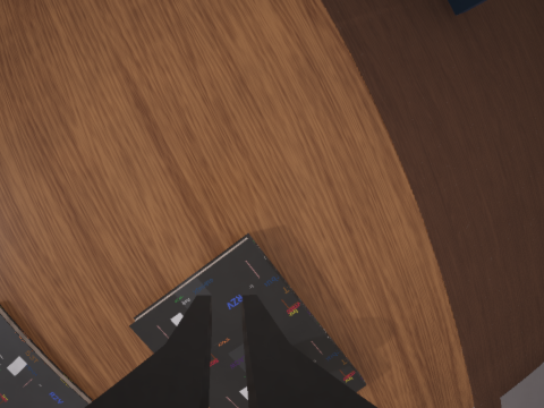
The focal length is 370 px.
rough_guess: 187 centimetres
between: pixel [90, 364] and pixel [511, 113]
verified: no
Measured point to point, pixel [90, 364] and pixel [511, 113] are 153.6 centimetres apart.
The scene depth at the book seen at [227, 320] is 28.8 centimetres.
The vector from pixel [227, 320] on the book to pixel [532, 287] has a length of 162.1 centimetres.
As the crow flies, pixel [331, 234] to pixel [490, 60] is 131.3 centimetres.
